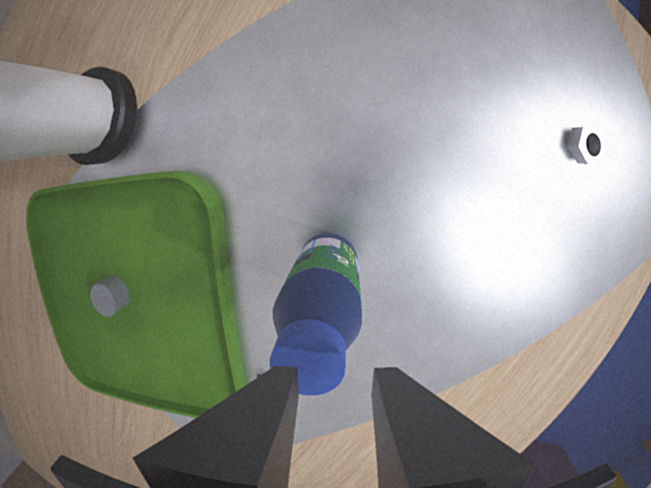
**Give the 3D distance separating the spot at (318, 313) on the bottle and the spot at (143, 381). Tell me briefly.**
It's about 0.291 m.

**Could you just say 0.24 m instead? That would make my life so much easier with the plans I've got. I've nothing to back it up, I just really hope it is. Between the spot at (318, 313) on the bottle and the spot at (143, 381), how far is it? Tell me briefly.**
Approximately 0.291 m.

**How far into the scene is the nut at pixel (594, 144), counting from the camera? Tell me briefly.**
Roughly 0.195 m from the viewpoint.

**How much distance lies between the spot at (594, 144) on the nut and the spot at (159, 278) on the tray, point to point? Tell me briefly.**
I get 0.404 m.

